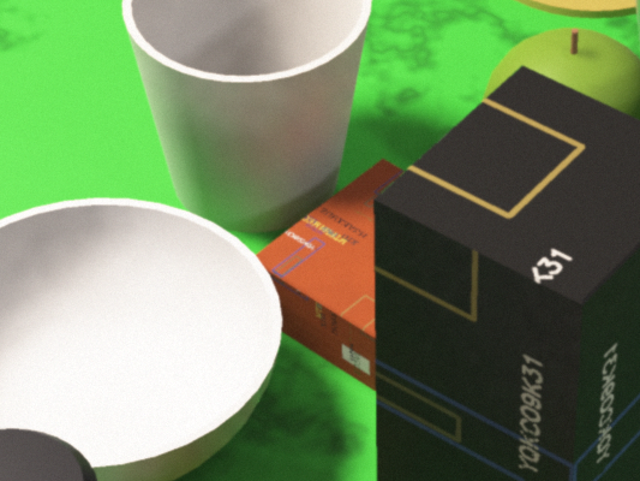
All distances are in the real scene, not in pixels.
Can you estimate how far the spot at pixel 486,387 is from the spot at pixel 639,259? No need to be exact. About 6 centimetres.
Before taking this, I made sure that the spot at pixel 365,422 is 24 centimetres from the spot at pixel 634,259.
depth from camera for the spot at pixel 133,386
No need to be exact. About 102 centimetres.
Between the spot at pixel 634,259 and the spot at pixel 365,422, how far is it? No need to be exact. 24 centimetres.
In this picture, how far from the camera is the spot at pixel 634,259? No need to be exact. About 79 centimetres.
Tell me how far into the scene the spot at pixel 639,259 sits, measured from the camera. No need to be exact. About 79 centimetres.
